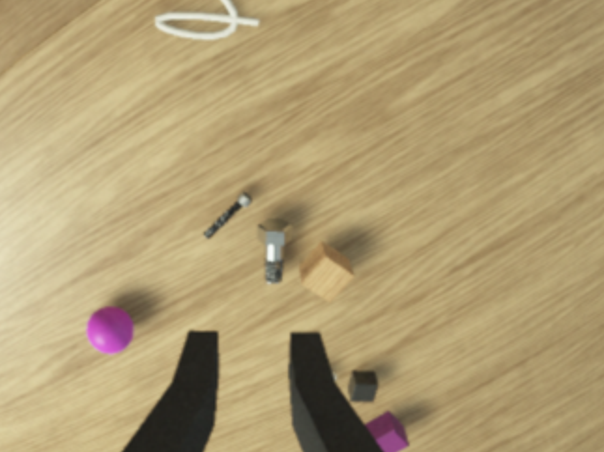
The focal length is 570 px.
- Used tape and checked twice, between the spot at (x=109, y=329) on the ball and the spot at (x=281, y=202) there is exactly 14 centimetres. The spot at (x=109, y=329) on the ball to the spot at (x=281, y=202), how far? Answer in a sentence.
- I get 14 centimetres.
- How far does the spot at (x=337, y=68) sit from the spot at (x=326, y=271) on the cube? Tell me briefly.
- 12.5 centimetres
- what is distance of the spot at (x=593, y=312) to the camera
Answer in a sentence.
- The camera is 42.1 centimetres from the spot at (x=593, y=312).
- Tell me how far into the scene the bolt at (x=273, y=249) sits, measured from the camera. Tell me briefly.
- Depth: 35.7 centimetres.
